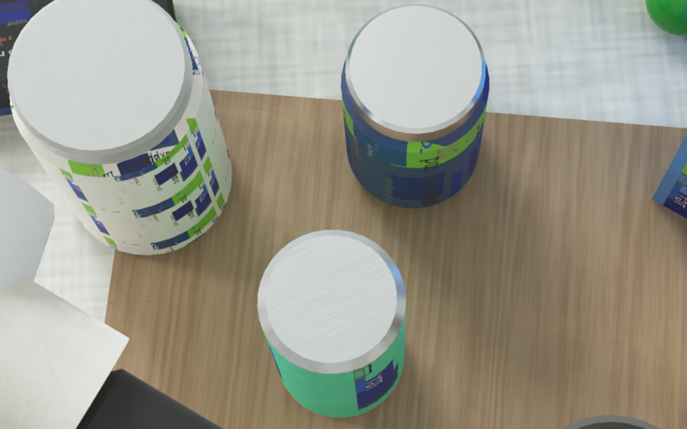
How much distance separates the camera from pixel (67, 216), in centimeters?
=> 79.9
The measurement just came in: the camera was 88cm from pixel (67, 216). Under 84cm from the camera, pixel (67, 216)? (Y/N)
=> N
